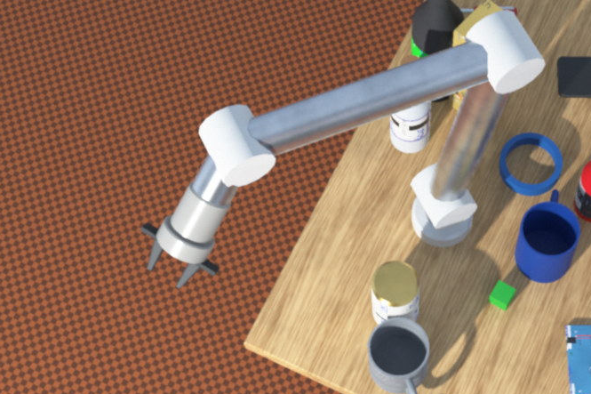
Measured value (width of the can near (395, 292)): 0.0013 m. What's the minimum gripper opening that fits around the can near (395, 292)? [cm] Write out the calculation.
0.0013 m can't be right, so I'll go by the picture.
Distance: about 184.1 cm
Edges: (371, 292), (419, 292)
Span in pixels = 419 - 371 = 48 px
Focal length: about 1360 px
Physical span = distance * span in pixels / focal length = 184.1 * 48 / 1360 = 6.5 cm
